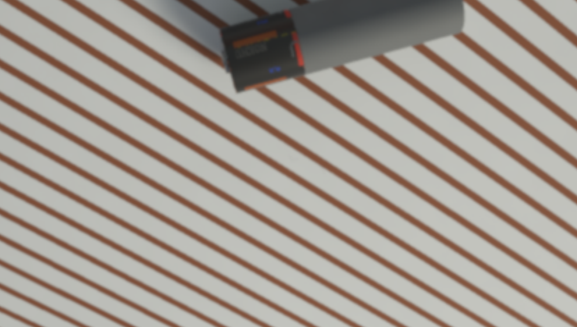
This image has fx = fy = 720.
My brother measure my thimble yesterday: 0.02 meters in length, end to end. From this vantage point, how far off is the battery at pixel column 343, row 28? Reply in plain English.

It's roughly 0.22 meters from the lens.

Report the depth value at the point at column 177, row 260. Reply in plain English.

Approximately 0.27 meters.

